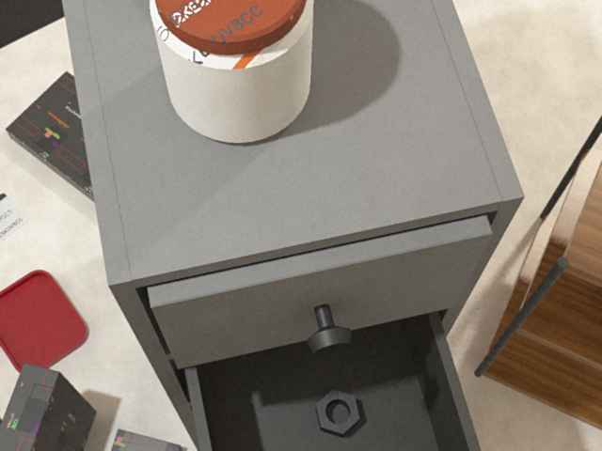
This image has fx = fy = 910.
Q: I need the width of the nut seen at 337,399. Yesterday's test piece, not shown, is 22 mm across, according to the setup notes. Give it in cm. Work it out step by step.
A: Depth ≈ 73.4 cm
Edge pixels: (316, 407), (358, 420)
Size in the image = √((358 - 316)² + (420 - 407)²) = 44 px
Physical size = depth · size in the image / focal length = 73.4 · 44 / 910 = 3.5 cm
